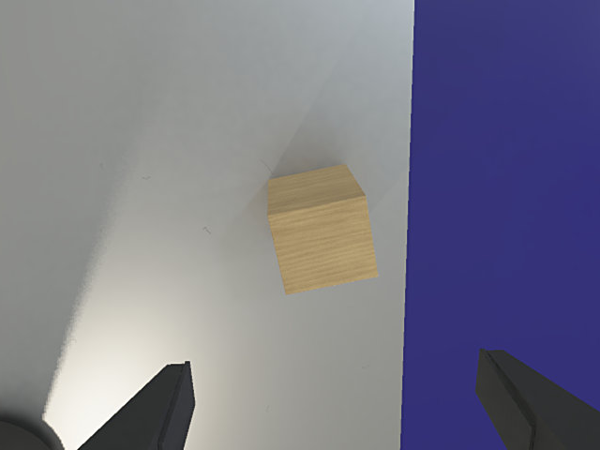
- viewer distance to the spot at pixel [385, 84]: 25.4 cm
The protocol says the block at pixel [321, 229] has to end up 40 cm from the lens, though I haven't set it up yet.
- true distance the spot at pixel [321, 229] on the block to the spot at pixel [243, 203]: 7.3 cm
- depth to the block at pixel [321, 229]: 21.3 cm
